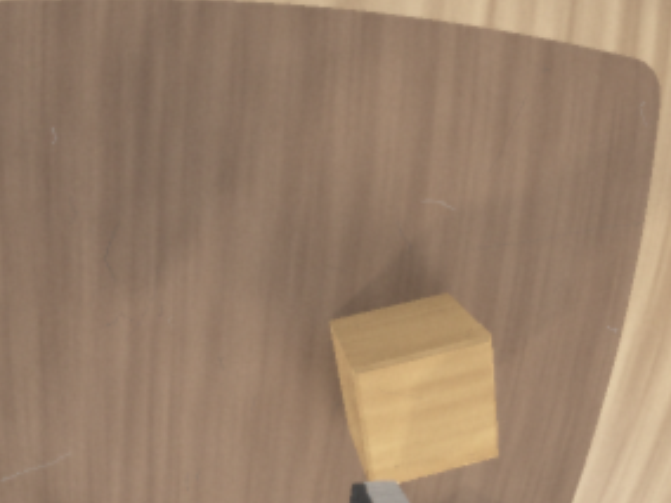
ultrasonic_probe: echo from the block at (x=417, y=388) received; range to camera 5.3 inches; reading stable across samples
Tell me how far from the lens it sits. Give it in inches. 5.3 inches
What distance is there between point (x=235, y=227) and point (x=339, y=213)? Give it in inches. About 0.9 inches
